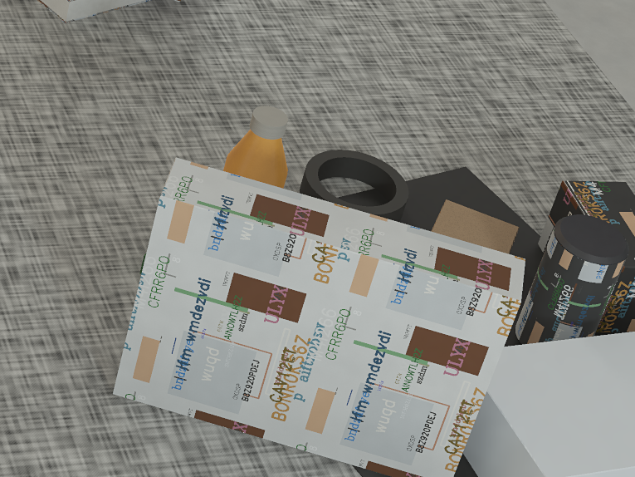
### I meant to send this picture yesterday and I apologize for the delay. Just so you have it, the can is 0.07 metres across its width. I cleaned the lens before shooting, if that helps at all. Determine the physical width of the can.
0.07 metres.

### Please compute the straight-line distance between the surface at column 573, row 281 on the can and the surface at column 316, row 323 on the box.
0.3 metres.

